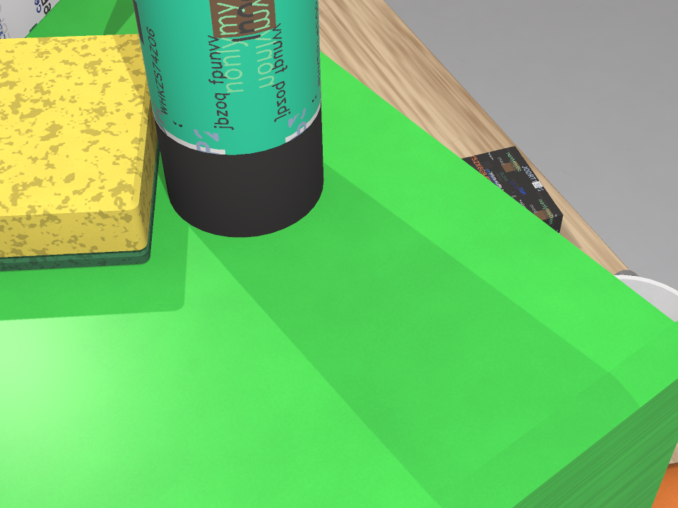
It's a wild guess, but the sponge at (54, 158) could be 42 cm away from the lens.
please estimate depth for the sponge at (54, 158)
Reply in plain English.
The sponge at (54, 158) sits about 36.8 cm away.
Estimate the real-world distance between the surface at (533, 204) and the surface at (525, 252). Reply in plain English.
My estimate is 35 cm.
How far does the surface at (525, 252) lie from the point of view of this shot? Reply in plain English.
37.4 cm or so.
